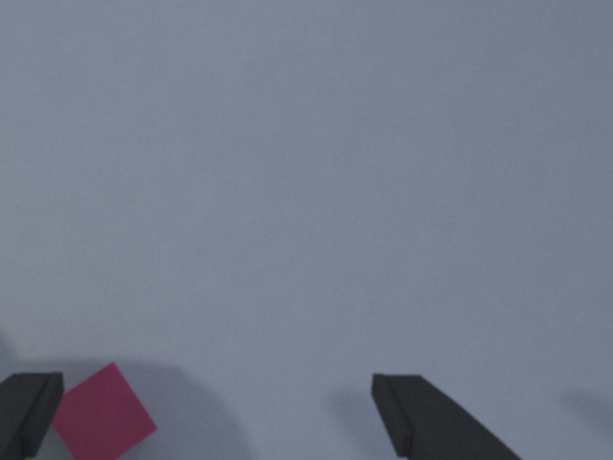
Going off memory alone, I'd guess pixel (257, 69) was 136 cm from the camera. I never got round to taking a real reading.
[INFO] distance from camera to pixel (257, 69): 28 cm.
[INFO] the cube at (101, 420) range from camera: 19 cm.
